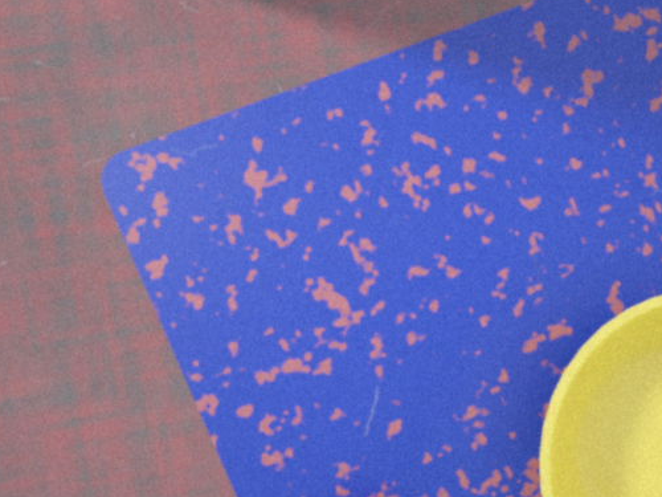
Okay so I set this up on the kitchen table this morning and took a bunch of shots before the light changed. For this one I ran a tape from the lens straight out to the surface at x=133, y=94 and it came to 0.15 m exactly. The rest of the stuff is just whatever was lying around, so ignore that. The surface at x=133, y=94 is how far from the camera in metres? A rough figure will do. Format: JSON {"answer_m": 0.15}
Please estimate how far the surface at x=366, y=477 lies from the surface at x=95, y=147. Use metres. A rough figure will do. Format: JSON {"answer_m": 0.11}
